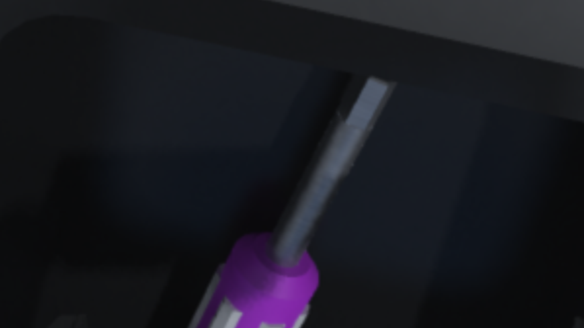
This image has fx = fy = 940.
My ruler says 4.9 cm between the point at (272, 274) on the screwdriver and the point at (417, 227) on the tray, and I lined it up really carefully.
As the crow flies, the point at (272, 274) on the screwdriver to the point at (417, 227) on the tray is 4.9 cm.
